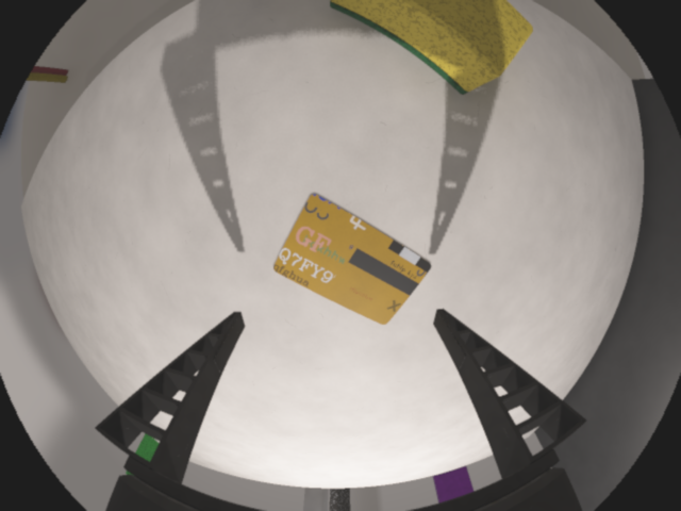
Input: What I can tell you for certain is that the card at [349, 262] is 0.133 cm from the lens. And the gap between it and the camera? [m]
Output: Roughly 0.133 metres. The 0.133 cm figure must have the wrong number or unit.
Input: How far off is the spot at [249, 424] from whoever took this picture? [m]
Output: Looks like 0.216 metres.
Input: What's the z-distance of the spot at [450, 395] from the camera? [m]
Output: Its depth is about 0.19 metres.
